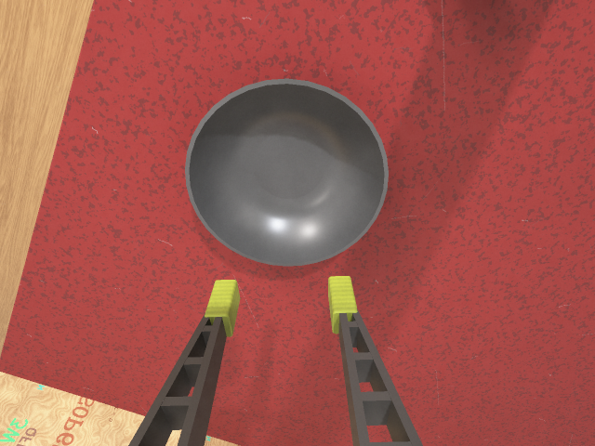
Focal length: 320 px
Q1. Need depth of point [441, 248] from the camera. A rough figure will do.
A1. 33 centimetres

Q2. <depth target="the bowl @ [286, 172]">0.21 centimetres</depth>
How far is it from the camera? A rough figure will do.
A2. I think there's been a mix-up: it looks like 28 centimetres, not 0.21 centimetres.

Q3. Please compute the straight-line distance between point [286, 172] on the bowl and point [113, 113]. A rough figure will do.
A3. 15 centimetres

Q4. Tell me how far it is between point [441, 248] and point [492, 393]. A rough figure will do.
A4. 28 centimetres

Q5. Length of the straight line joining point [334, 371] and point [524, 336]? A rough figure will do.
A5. 24 centimetres

